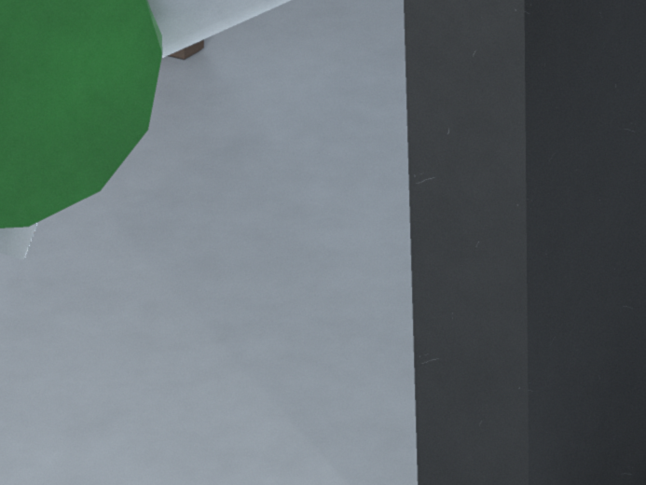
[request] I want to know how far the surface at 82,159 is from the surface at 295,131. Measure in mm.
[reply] 2631
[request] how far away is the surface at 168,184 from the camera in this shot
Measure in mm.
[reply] 3349
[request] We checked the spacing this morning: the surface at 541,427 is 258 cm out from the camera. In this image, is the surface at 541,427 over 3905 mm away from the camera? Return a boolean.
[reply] false
